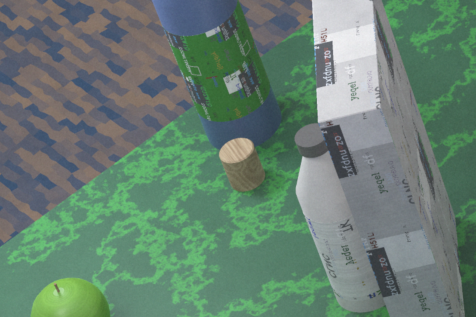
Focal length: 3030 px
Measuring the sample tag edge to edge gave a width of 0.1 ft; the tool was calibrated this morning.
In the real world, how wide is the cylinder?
0.1 ft
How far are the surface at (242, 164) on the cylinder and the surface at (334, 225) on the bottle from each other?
0.8 ft
